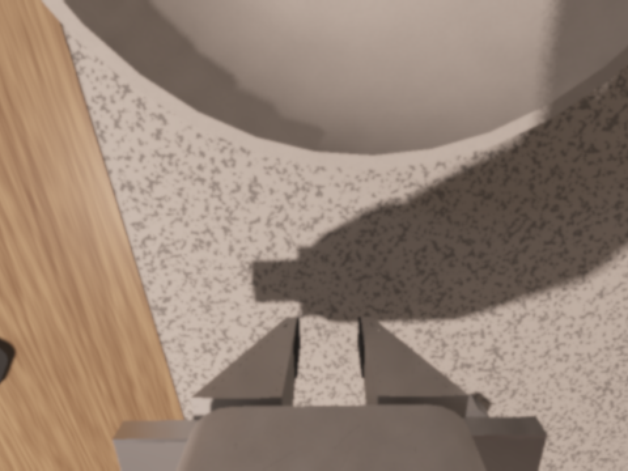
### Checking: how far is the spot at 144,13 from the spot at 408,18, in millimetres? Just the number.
67

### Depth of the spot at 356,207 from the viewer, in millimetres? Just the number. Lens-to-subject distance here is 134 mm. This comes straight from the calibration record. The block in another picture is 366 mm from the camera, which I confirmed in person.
134

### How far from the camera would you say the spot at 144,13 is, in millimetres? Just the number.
88

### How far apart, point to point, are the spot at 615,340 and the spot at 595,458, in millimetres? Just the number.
68

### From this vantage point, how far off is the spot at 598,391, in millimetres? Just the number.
164

